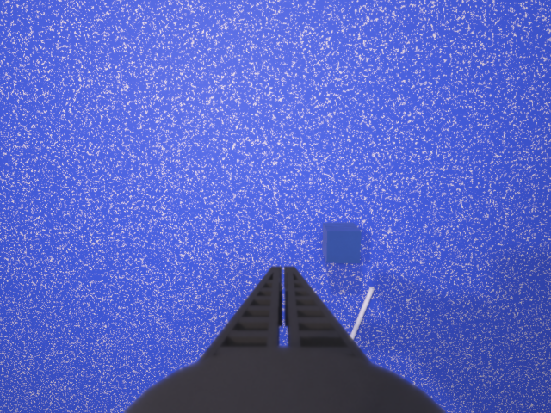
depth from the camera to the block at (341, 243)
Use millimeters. About 236 mm from the camera.
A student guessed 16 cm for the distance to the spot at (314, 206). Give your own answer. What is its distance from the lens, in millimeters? I'd estimate 258 mm.
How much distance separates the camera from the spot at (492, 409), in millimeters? Its depth is about 295 mm.
